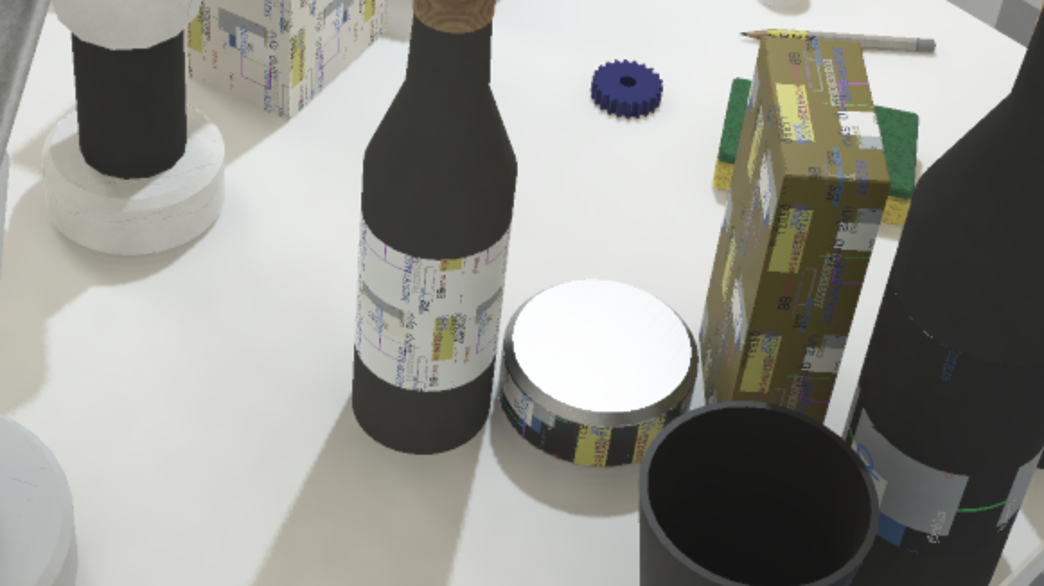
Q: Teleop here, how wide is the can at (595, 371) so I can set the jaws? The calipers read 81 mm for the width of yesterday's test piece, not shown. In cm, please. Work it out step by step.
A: Depth ≈ 80.8 cm
Endpoints: (502, 358), (692, 389)
Size in pixels = √((692 - 502)² + (389 - 358)²) = 193 px
Focal length ≈ 1900 px
Physical size = depth × size in pixels / focal length = 80.8 × 193 / 1900 = 8.2 cm
